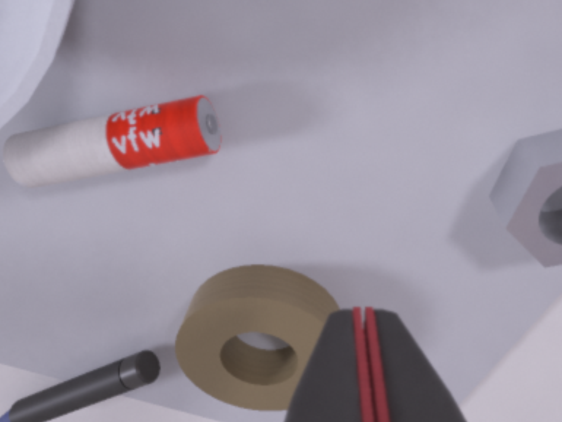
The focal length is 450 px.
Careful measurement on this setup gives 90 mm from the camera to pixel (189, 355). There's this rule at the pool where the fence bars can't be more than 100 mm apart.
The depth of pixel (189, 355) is 90 mm.
